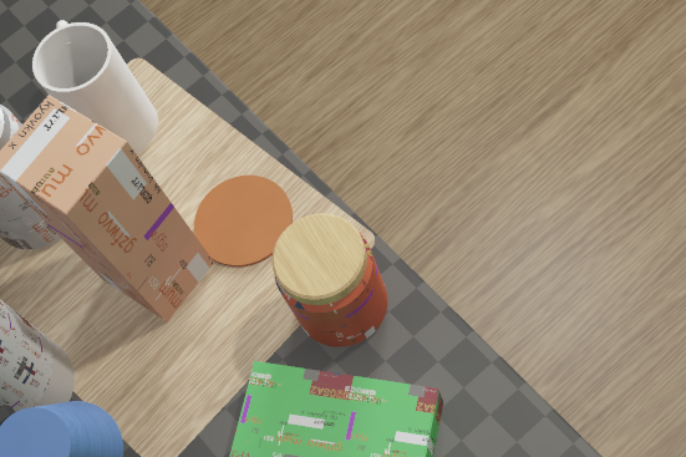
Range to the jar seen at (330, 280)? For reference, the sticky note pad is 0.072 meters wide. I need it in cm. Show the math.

Actual span ≈ 7.1 cm
Edge pixels: (286, 302), (372, 259)
Span in pixels = sqrt((372 - 286)^2 + (302 - 259)^2) = 96 px
Focal length ≈ 1070 px
Distance from the camera = focal length * actual span / span in pixels = 1070 * 7.1 / 96 = 79.1 cm
